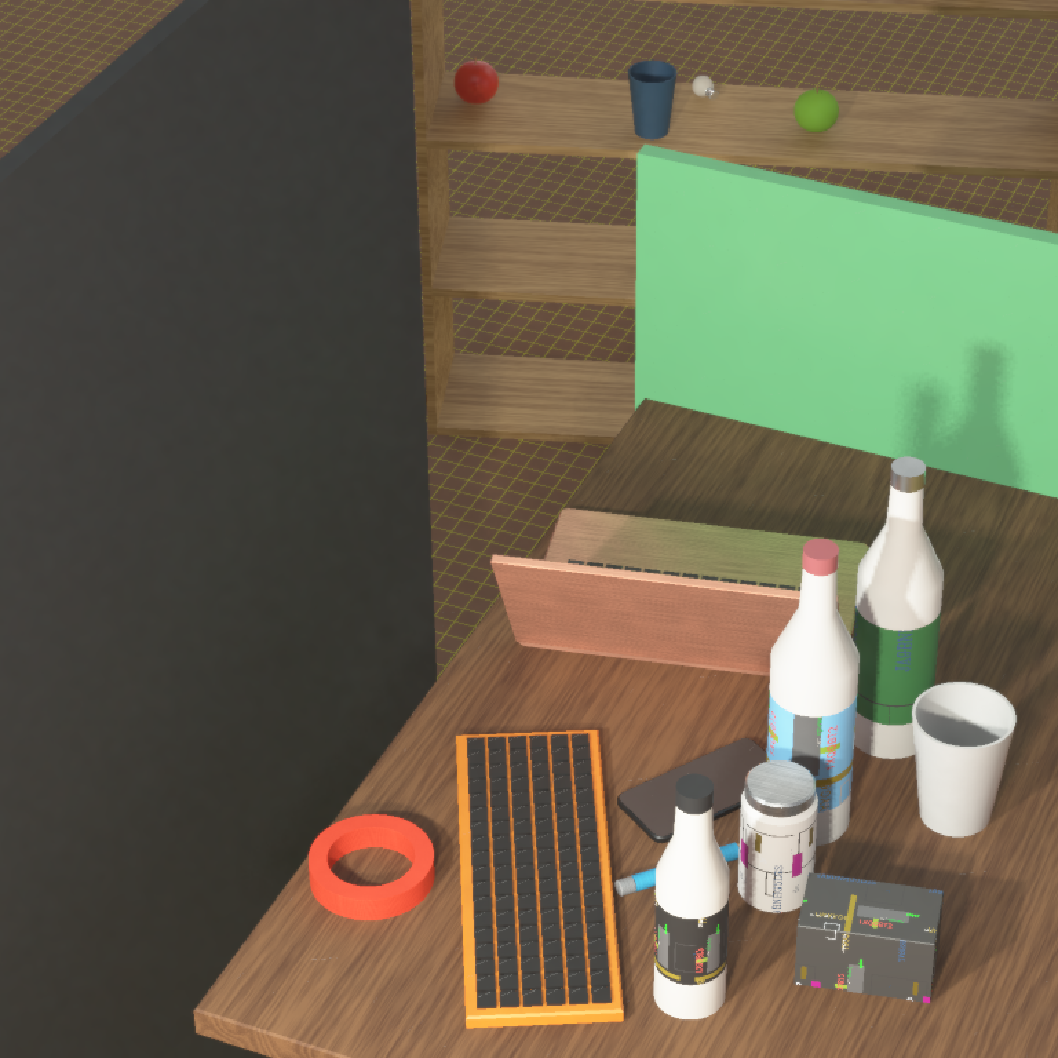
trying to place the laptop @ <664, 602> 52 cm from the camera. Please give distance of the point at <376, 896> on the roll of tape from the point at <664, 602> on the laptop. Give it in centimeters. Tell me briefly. Somewhere around 38 centimetres.
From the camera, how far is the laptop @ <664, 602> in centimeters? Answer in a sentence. Its depth is about 282 centimetres.
